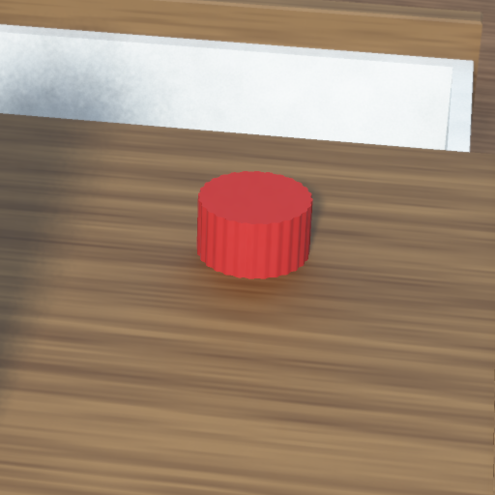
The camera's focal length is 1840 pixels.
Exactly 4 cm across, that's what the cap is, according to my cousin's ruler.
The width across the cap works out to 4 cm.
